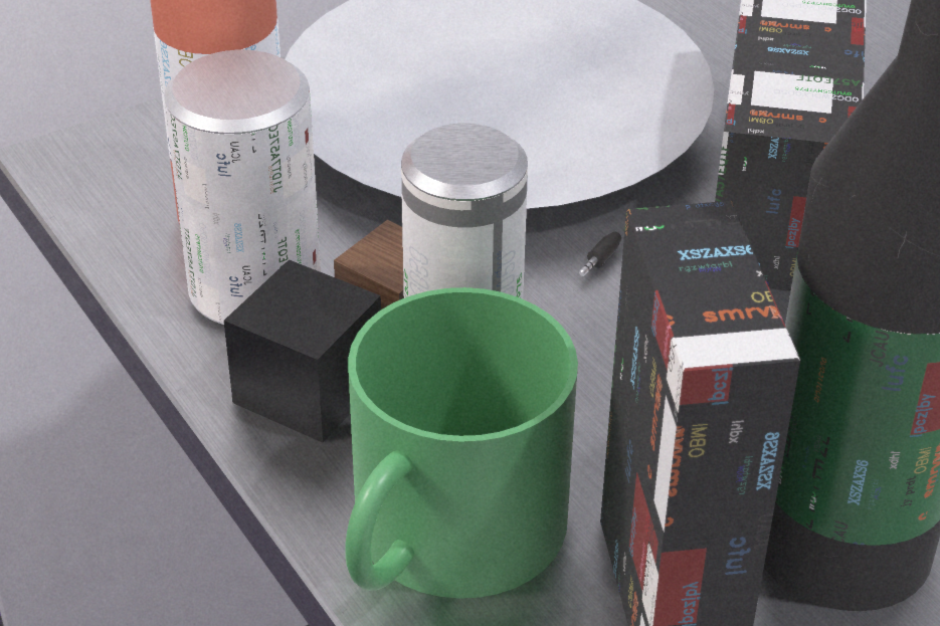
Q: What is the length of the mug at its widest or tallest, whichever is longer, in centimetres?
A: 12.8
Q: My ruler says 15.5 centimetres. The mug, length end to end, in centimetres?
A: 15.5
